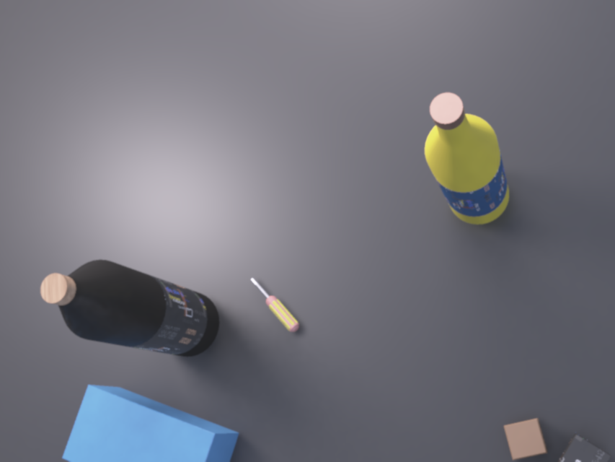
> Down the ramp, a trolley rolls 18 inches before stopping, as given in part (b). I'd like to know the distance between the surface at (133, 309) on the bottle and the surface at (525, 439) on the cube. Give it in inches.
18
